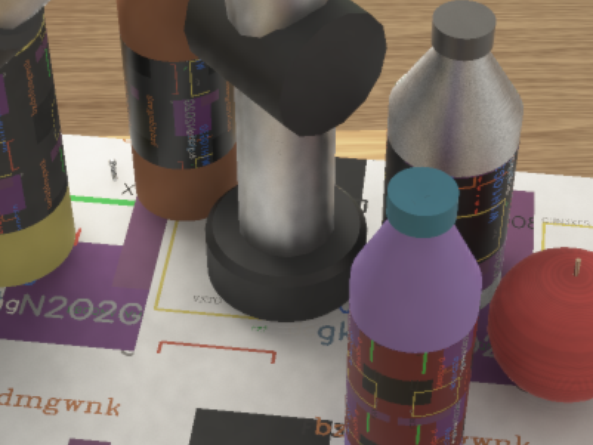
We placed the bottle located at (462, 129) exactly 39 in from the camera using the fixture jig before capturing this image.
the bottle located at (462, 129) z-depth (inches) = 39
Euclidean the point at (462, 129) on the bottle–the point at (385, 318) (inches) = 6.3
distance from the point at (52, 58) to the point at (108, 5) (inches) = 7.9
